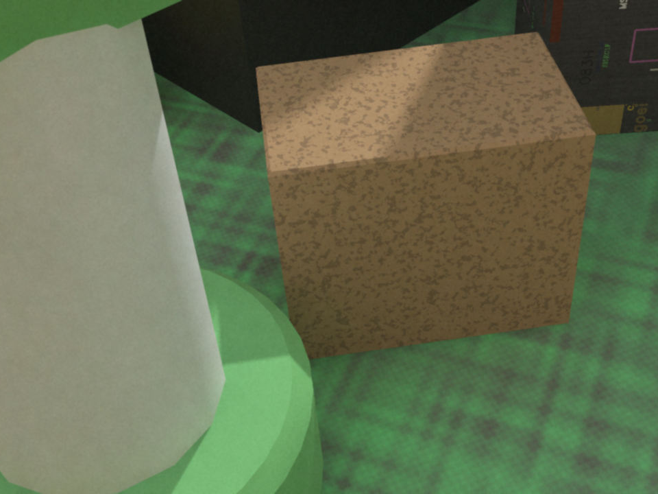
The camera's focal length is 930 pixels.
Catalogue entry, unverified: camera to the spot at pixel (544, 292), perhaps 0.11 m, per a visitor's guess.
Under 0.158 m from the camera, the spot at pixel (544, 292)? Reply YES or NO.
NO
